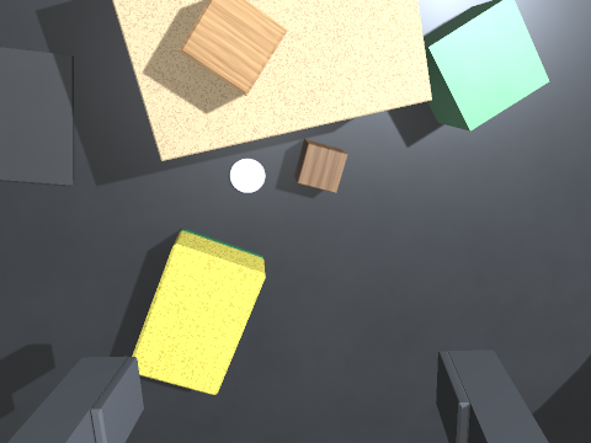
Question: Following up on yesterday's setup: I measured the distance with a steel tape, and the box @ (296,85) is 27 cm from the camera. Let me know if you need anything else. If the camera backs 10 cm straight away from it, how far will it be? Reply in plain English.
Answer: That would be 37 cm.

